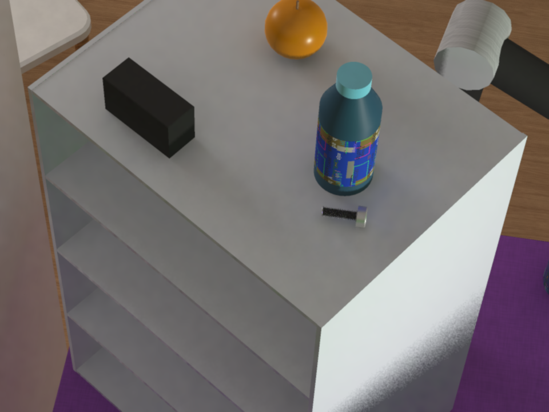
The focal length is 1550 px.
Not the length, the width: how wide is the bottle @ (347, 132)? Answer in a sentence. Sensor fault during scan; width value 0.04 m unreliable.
I'd say 0.05 m.
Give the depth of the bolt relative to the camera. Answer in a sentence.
It's about 1.38 m away.
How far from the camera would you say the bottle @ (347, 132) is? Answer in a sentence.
I'd say 1.33 m.
